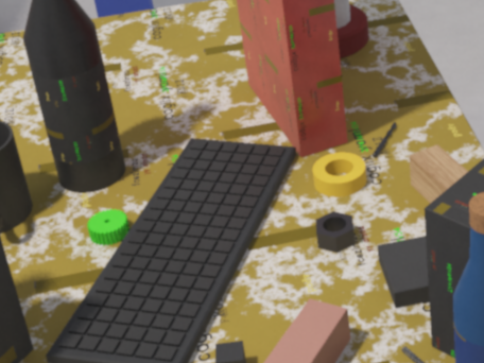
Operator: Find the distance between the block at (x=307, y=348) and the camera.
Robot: About 1001 millimetres
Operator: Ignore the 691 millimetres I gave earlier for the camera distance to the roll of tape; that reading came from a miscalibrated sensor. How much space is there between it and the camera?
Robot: About 1244 millimetres
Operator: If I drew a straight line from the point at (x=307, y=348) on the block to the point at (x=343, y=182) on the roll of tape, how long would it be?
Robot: About 273 millimetres
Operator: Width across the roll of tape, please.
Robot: About 58 millimetres
